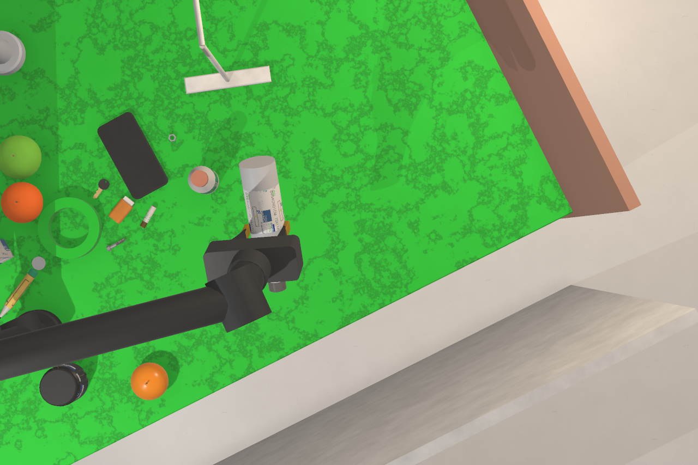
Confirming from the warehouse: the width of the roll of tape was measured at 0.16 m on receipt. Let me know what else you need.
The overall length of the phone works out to 0.21 m.
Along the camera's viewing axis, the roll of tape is 3.2 m out.
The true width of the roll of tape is 0.16 m.
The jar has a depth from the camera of 3.1 m.
